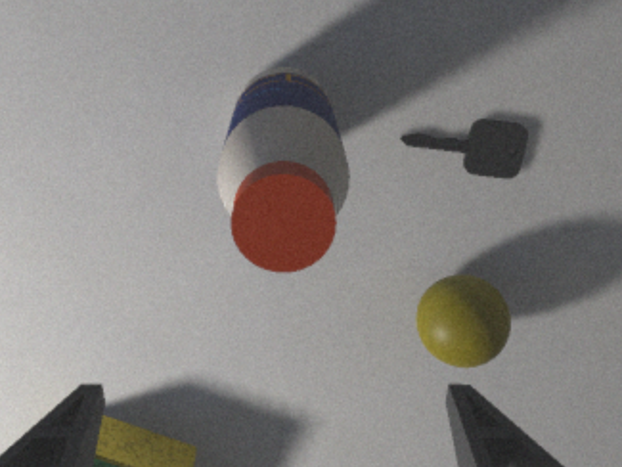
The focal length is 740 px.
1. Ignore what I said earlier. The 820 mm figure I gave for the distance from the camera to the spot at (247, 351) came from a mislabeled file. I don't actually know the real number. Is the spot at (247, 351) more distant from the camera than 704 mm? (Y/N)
N
